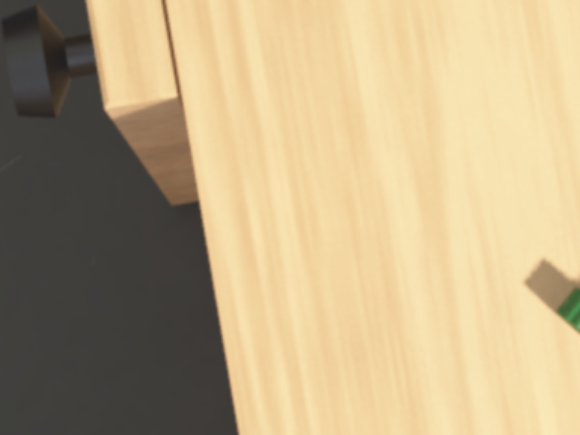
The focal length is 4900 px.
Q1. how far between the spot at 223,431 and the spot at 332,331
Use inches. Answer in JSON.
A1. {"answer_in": 19.1}

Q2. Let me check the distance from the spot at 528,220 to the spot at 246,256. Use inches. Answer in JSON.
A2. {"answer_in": 2.1}

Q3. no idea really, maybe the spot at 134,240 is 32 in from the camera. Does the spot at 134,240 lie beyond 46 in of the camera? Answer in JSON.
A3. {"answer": true}

